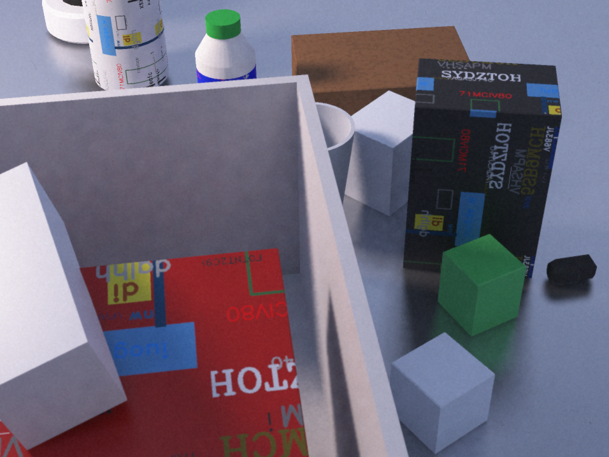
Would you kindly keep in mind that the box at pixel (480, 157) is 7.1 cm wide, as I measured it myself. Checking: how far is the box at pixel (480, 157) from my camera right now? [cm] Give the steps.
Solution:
Actual size = 7.1 cm (from the question)
Endpoints: (410, 161), (551, 172)
Size in pixels = sqrt((551 - 410)**2 + (172 - 161)**2) = 141 px
Focal length ~ 970 px
Distance = focal length * actual size / size in pixels = 970 * 7.1 / 141 = 48.8 cm
